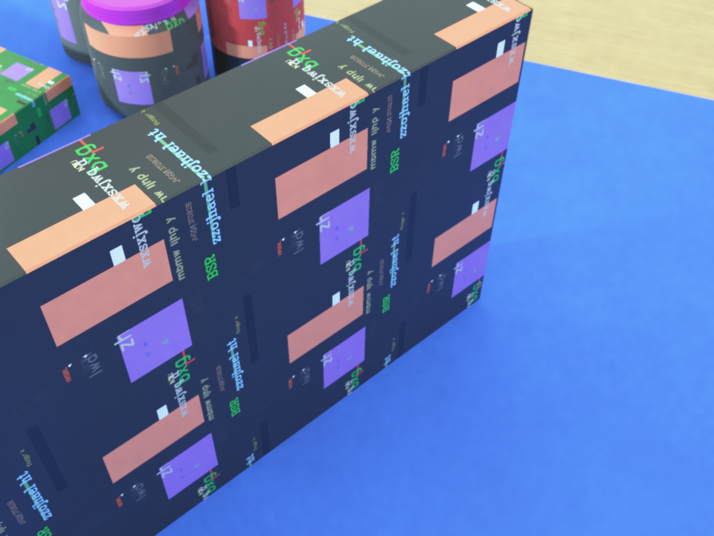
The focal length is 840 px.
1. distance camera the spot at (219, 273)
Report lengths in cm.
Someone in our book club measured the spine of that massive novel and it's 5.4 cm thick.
Roughly 34.1 cm from the viewpoint.
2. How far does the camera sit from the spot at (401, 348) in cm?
The spot at (401, 348) sits about 50.1 cm away.
